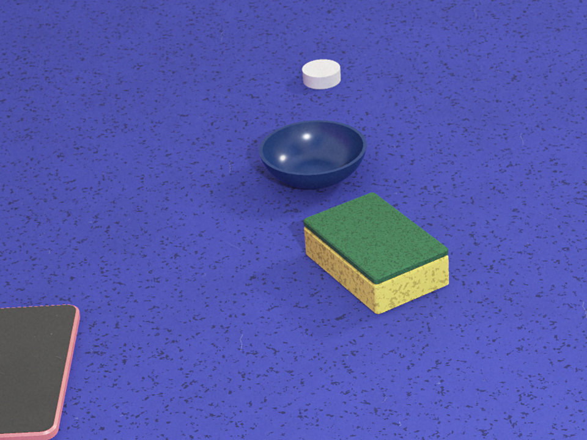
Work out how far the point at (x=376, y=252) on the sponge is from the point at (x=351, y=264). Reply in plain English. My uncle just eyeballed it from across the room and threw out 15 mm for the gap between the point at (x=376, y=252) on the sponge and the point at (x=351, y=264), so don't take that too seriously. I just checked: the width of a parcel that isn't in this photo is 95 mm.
Measured in 3D, the distance from the point at (x=376, y=252) on the sponge to the point at (x=351, y=264) is 21 mm.
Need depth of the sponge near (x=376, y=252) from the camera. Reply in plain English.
Along the camera's viewing axis, the sponge near (x=376, y=252) is 1217 mm out.
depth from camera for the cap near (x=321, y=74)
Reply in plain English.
The range from the camera to the cap near (x=321, y=74) is 1505 mm.
